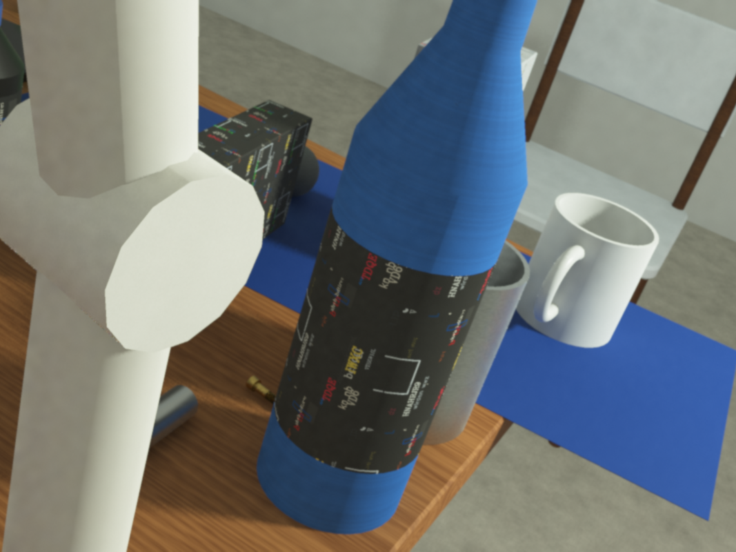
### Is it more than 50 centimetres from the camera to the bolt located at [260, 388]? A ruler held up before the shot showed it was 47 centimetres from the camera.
no

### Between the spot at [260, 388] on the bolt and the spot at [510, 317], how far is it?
13 centimetres

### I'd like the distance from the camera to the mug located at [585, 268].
58 centimetres

